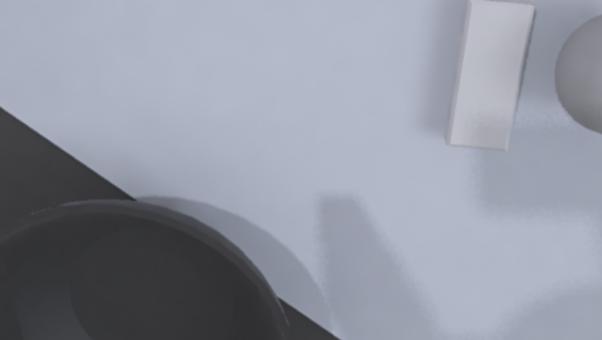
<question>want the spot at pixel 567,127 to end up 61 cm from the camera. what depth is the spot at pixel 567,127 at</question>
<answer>24.7 cm.</answer>
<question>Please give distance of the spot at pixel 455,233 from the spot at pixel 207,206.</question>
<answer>9.7 cm.</answer>
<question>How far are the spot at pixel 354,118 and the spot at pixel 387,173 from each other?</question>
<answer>2.5 cm.</answer>
